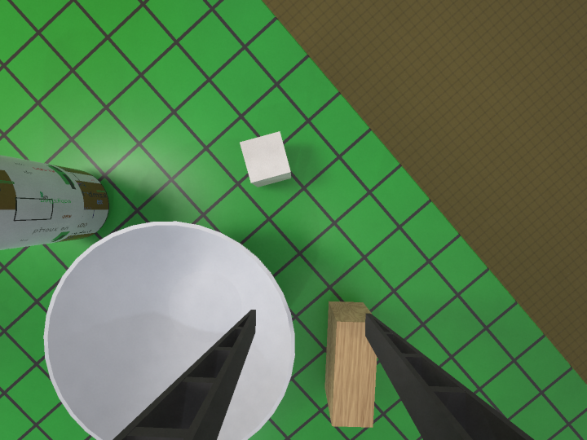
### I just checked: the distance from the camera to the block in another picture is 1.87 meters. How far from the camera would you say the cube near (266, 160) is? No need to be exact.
I'd say 0.19 meters.

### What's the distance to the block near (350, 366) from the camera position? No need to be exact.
Estimated at 0.19 meters.

